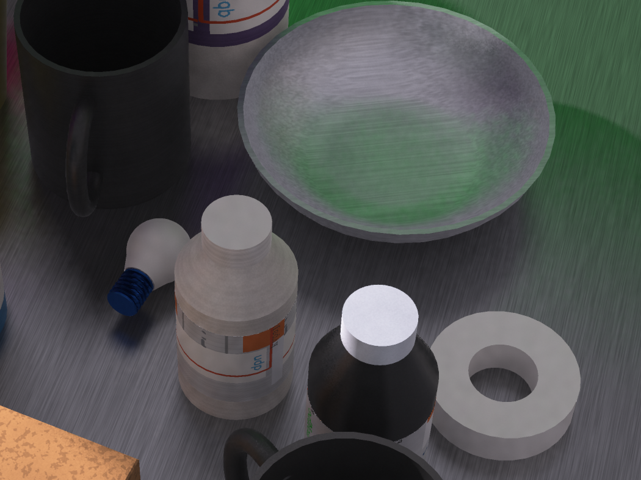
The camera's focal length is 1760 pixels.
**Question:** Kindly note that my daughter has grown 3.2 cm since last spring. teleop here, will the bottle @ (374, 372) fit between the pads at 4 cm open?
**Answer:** no

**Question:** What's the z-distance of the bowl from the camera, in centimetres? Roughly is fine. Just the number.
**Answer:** 92

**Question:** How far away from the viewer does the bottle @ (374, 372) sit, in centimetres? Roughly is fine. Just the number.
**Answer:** 69

